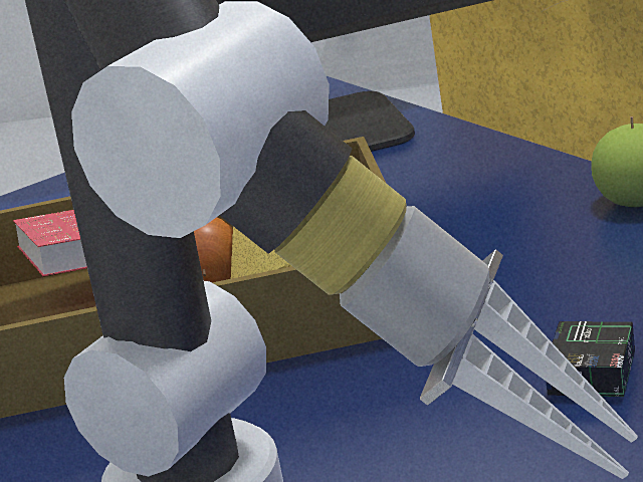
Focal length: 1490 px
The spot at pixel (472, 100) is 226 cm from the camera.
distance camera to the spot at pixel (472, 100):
226 cm.
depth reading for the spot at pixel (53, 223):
154 cm.
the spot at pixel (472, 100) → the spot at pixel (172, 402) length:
126 cm.
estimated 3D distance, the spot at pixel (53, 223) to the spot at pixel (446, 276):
72 cm.
